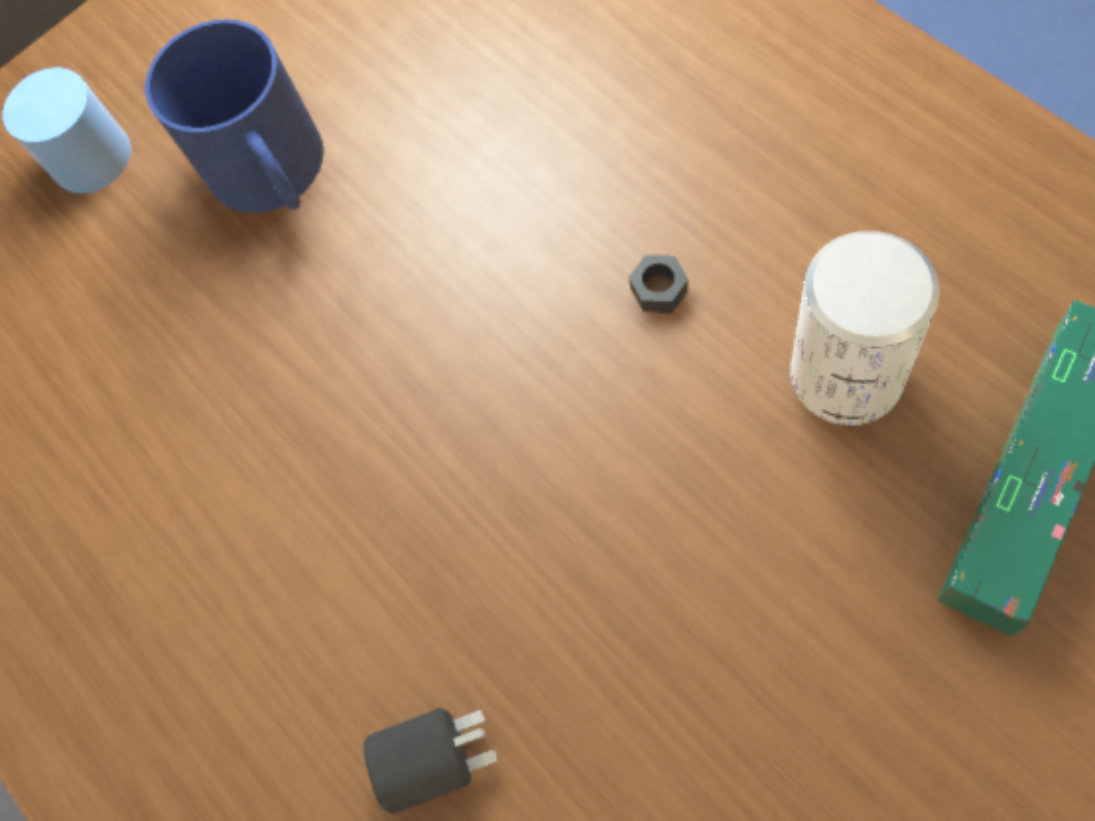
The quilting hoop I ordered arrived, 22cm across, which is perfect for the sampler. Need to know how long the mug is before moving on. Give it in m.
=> The true length of the mug, not its pixel size, is 0.134 m.
